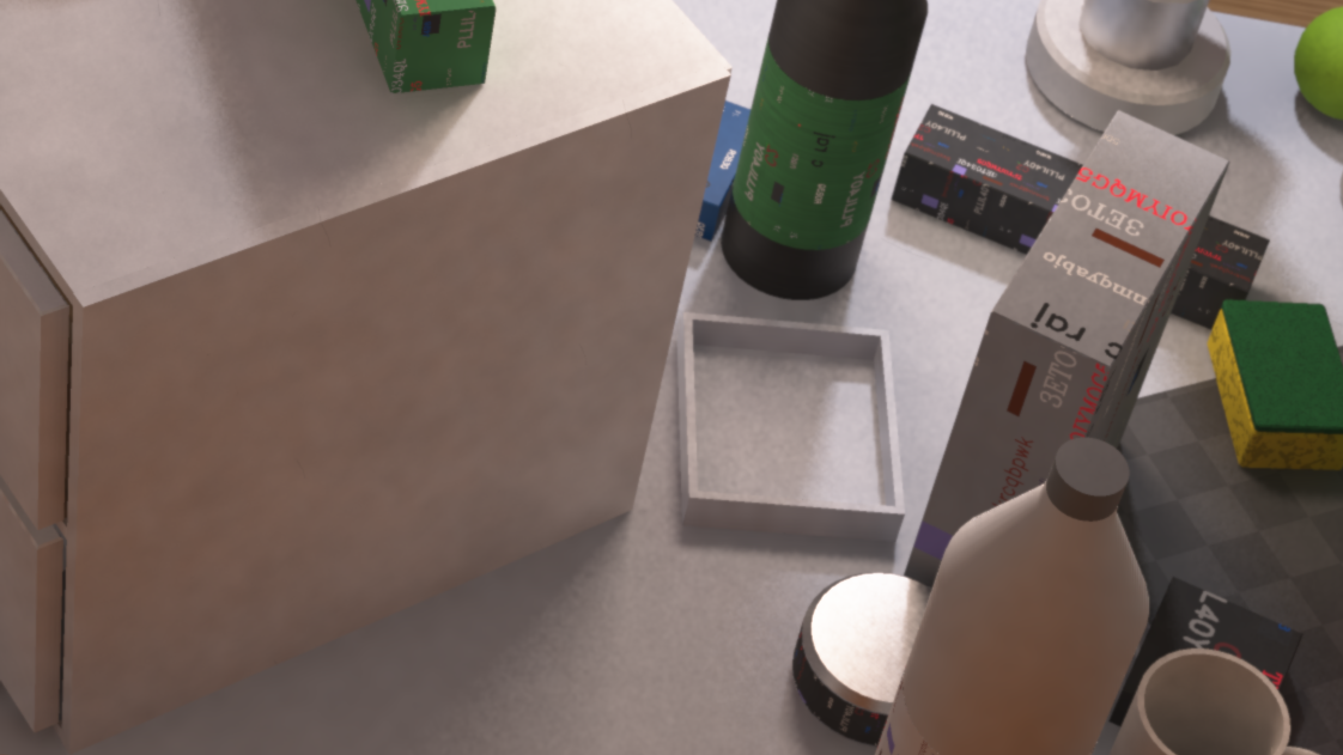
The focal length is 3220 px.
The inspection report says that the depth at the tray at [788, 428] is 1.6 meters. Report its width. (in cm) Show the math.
Distance from the camera ≈ 160.0 cm (your figure)
Edge pixels: (679, 418), (897, 435)
Size in pixels = √((897 − 679)² + (435 − 418)²) = 219 px
Physical size = distance from the camera × size in pixels ÷ focal length = 160.0 × 219 ÷ 3220 = 10.9 cm
